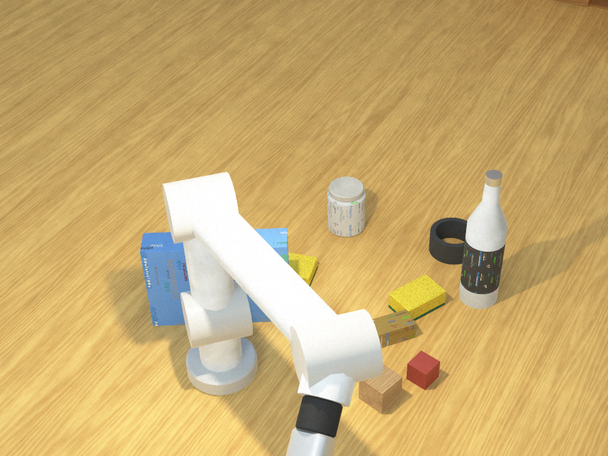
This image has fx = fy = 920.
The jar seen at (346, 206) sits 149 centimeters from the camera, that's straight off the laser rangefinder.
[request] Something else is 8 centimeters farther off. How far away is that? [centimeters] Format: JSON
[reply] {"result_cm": 157}
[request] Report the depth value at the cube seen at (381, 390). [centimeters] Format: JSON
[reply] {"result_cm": 123}
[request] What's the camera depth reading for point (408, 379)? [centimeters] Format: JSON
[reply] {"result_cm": 129}
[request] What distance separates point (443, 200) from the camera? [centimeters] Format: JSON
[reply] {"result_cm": 161}
